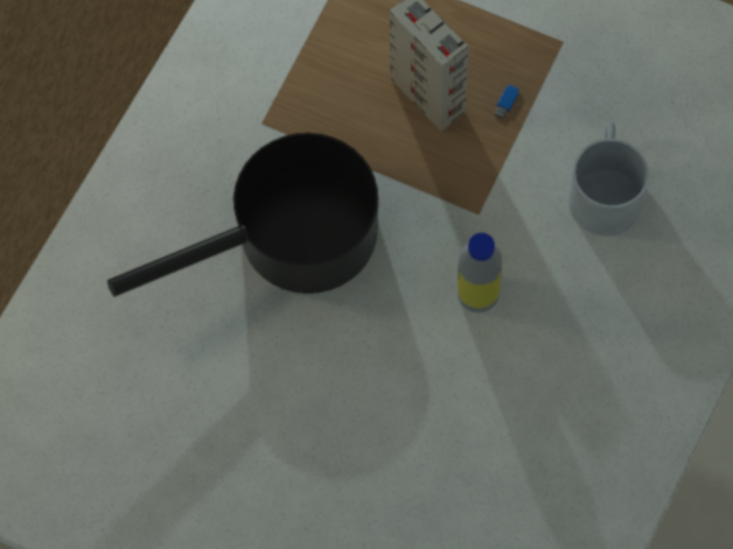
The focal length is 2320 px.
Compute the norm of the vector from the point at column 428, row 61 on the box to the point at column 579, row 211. 0.26 m.
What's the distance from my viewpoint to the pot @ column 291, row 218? 2.8 m.
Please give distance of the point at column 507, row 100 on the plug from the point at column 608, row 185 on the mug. 0.16 m.
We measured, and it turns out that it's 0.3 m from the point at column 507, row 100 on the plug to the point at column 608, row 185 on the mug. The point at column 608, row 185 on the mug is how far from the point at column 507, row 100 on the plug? 0.3 m.
